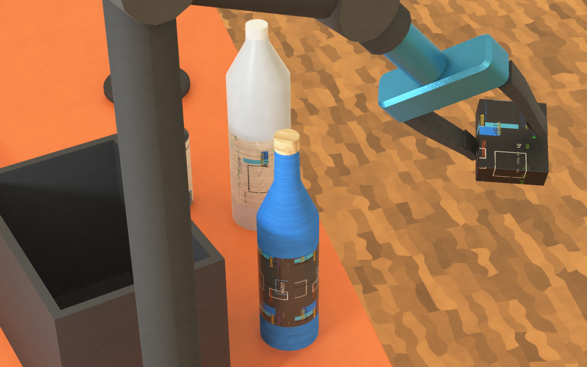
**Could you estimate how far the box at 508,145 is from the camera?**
129.8 cm, roughly.

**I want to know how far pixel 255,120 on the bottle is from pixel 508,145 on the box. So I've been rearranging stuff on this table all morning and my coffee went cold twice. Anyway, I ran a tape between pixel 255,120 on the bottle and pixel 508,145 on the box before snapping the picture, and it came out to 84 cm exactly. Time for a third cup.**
Straight line: 84 cm.

